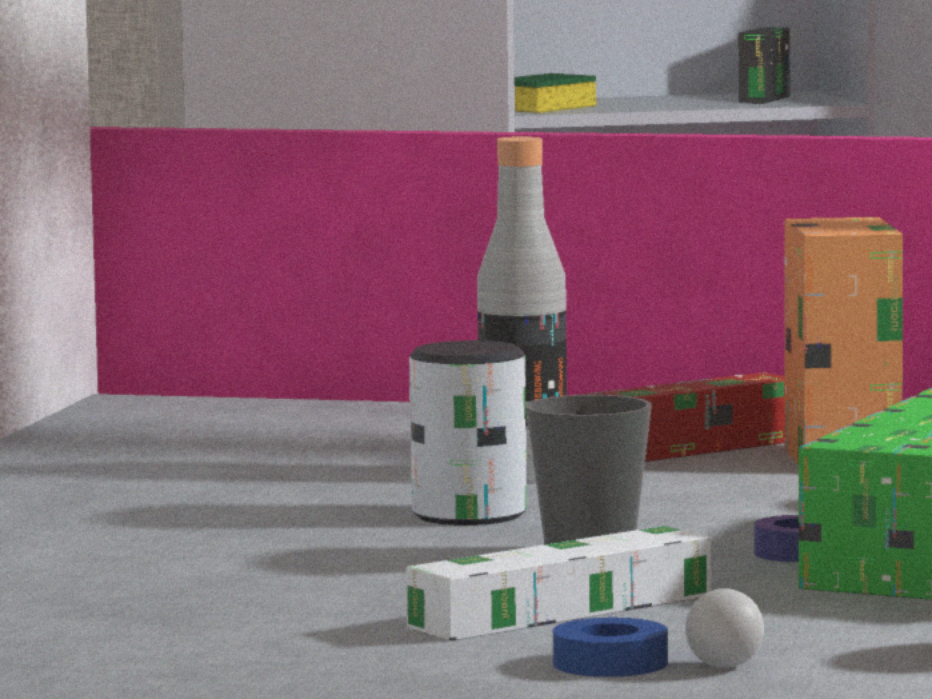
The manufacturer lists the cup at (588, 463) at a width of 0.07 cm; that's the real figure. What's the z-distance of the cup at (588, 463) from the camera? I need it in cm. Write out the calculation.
0.07 cm can't be right, so I'll go by the picture.
Physical size ≈ 6.7 cm
Opposite edges: (535, 472), (644, 457)
Apparent size = √((644 - 535)² + (472 - 457)²) = 110 px
Focal length ≈ 4020 px
Distance = focal length × physical size / apparent size = 4020 × 6.7 / 110 = 244.9 cm
